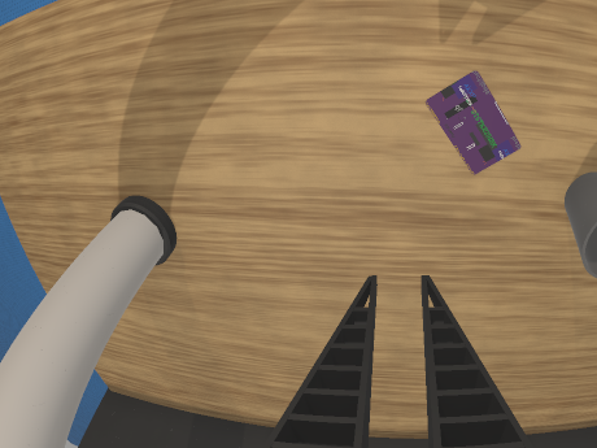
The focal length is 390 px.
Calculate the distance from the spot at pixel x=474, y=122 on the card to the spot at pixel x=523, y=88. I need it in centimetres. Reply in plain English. Around 5.4 cm, point to point.
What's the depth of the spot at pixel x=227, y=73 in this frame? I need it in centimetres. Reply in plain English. 34.1 cm, roughly.
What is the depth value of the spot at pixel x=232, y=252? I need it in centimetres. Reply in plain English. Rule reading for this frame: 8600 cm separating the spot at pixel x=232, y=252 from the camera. Roughly 45.6 cm. The 8600 cm figure must have the wrong number or unit.
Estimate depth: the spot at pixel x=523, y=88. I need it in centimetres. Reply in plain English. It's roughly 28 cm from the lens.
